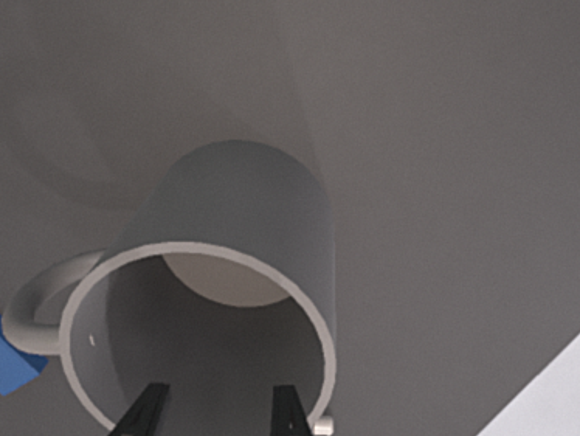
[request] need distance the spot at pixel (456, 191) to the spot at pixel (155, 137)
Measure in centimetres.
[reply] 12.6
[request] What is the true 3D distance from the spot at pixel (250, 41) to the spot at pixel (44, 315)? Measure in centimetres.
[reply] 16.5
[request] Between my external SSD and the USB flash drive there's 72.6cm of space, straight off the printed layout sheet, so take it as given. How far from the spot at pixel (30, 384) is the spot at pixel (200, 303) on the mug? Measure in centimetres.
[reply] 11.4
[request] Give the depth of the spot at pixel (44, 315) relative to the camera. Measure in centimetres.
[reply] 27.3
